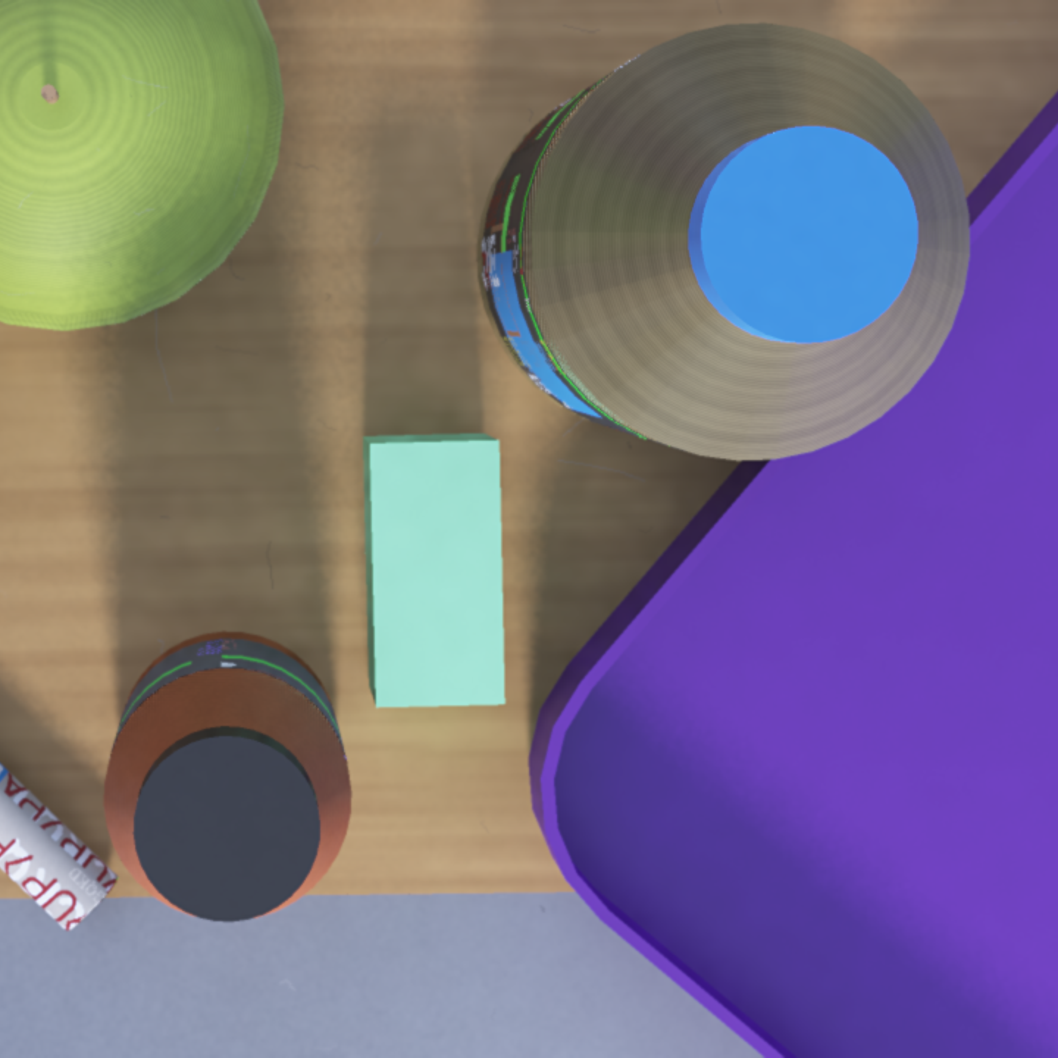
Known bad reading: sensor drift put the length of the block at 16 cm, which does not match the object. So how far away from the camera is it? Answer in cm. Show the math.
Actual span: about 4.9 cm
Edge pixels: (430, 436), (436, 704)
Apparent span = sqrt((436 - 430)^2 + (704 - 436)^2) = 268 px
Focal length: about 3320 px
Distance = focal length * actual span / apparent span = 3320 * 4.9 / 268 = 60.7 cm
